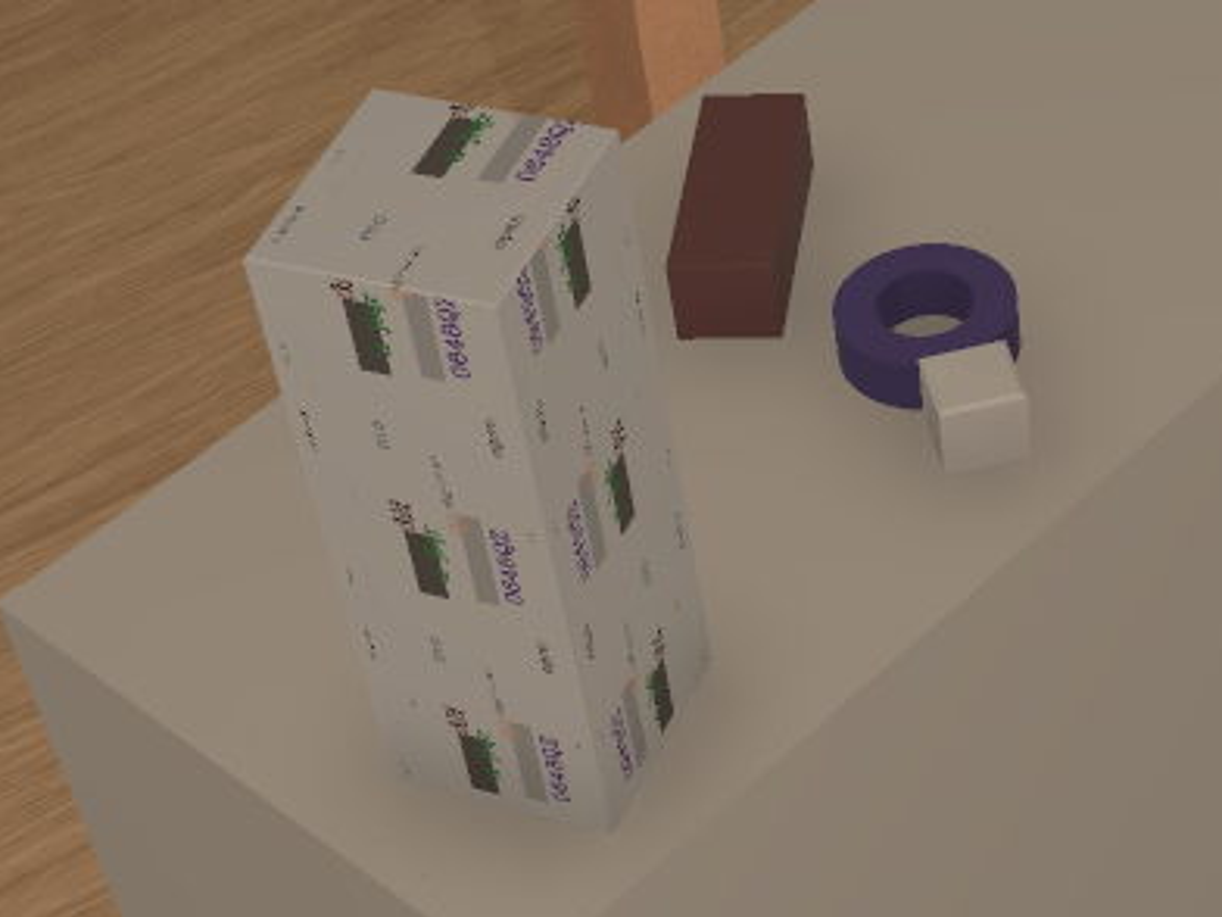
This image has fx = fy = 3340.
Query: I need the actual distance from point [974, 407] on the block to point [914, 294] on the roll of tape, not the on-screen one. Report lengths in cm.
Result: 7.9 centimeters
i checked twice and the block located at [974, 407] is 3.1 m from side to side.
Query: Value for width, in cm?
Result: Roughly 3.1 centimeters. The 3.1 m figure must have the wrong number or unit.
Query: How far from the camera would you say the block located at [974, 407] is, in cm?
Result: 101.6 centimeters from the camera.
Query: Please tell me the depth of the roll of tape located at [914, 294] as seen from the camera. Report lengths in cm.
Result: About 108.1 centimeters from the camera.
